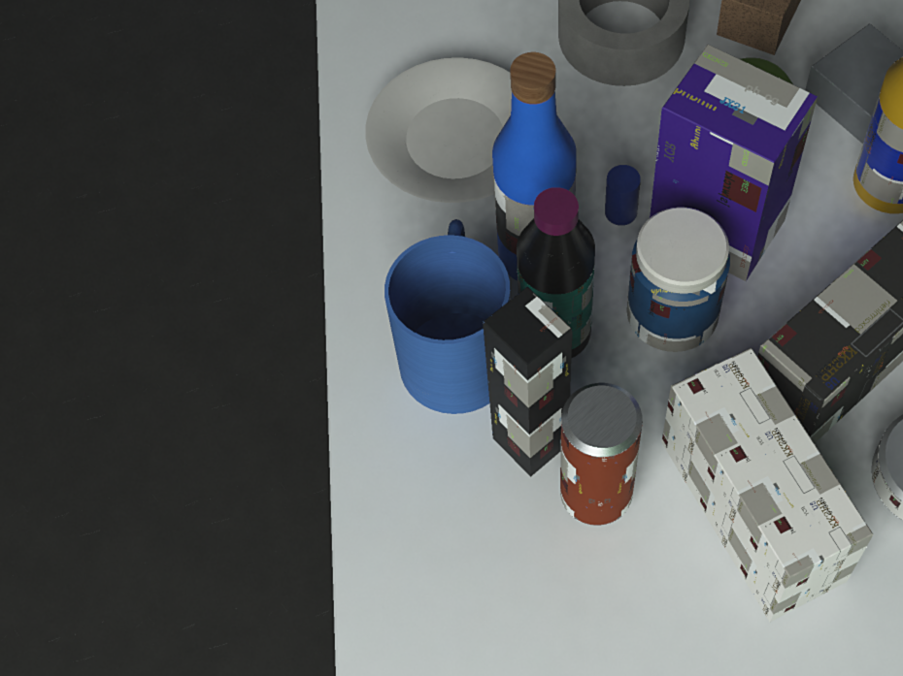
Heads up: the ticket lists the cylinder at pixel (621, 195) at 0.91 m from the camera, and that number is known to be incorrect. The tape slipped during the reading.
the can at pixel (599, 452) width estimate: 0.051 m
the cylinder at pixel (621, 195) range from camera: 1.136 m
